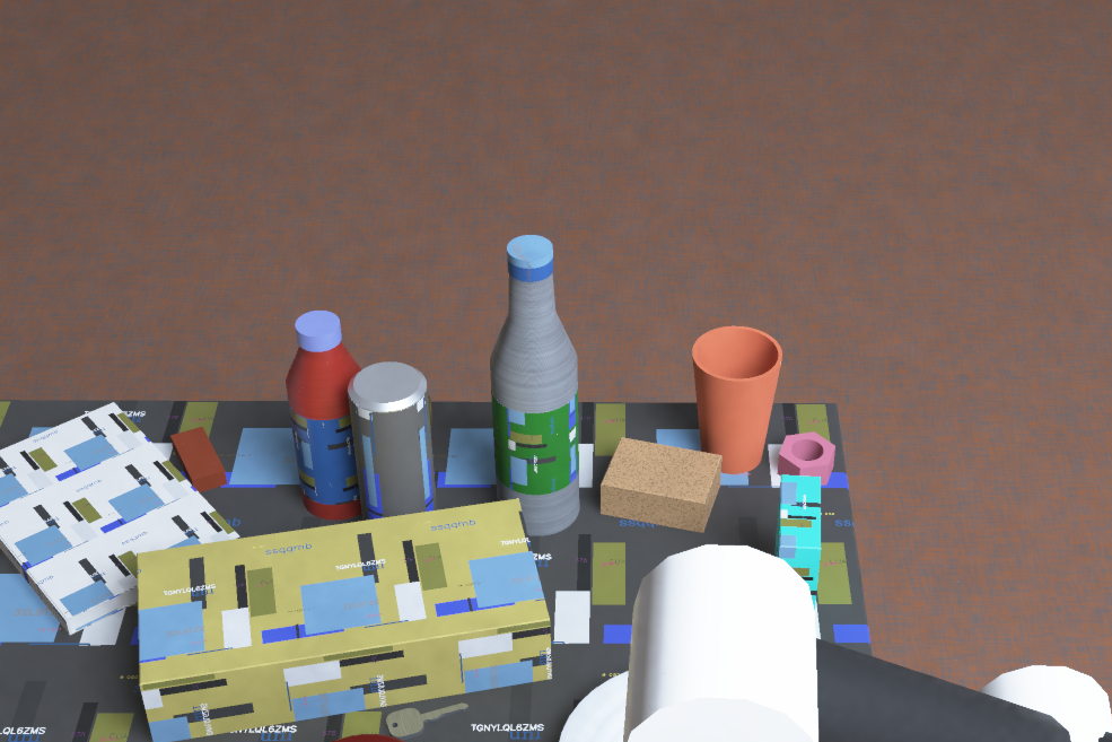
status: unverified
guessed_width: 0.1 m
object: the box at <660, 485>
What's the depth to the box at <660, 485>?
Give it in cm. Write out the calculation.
True size: about 8.3 cm
Edge pixels: (605, 474), (716, 495)
Size in pixels = sqrt((716 - 605)^2 + (495 - 474)^2) = 113 px
Focal length: about 1830 px
Depth = focal length * true size / size in pixels = 1830 * 8.3 / 113 = 134.4 cm
